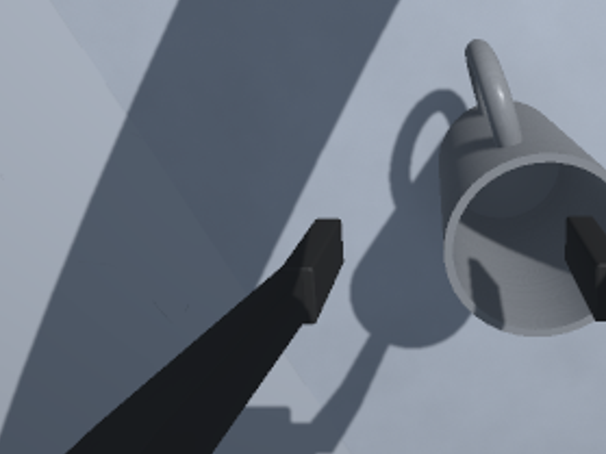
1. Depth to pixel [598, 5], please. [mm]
190
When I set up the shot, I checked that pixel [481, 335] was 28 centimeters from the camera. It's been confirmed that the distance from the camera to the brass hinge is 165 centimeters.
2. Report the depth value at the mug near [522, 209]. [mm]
238
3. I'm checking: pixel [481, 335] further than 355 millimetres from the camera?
No
